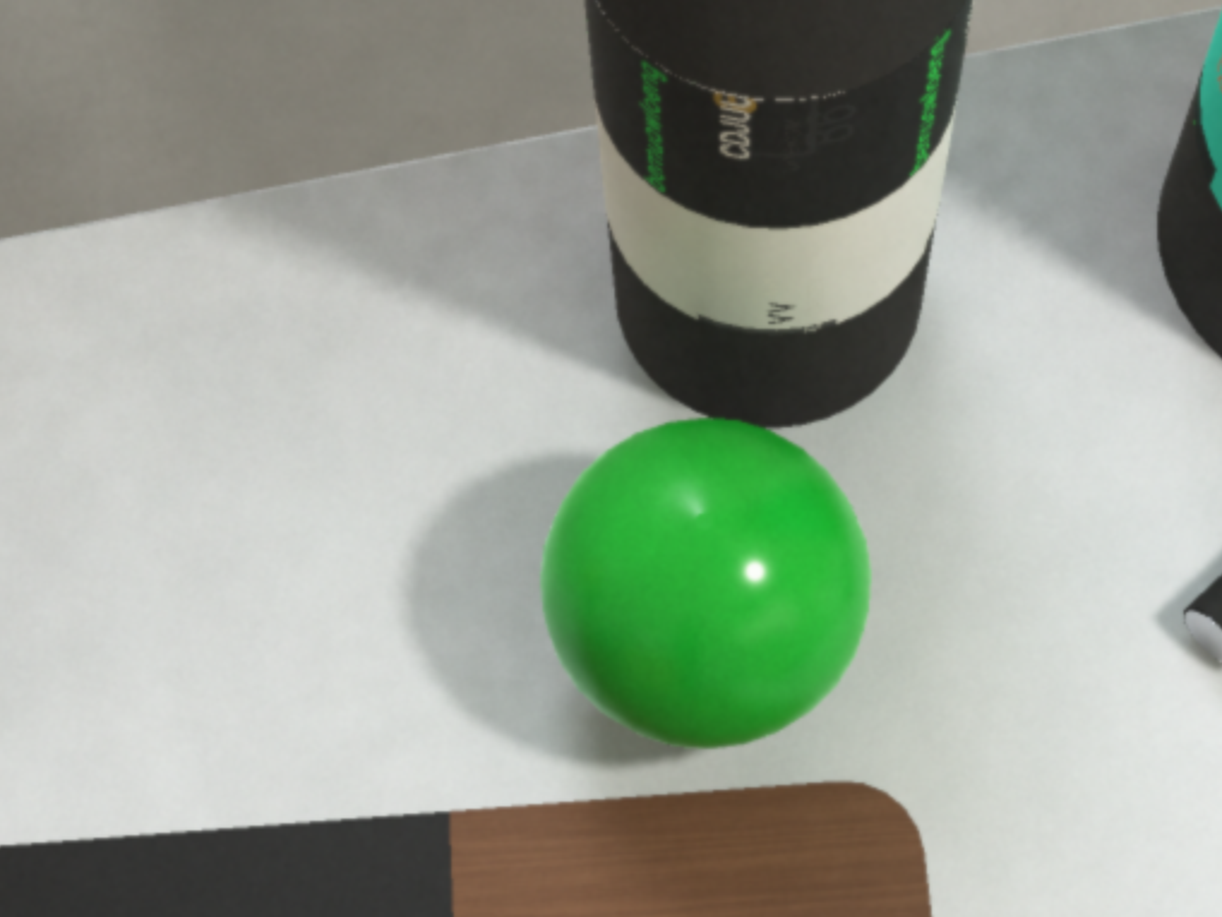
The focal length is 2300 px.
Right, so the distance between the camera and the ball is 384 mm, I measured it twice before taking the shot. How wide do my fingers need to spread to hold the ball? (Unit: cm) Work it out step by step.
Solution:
Depth ≈ 38.4 cm (from the question)
Endpoints: (541, 583), (870, 583)
Apparent size = 870 - 541 = 329 px
Real size = depth · apparent size / focal length = 38.4 · 329 / 2300 = 5.5 cm
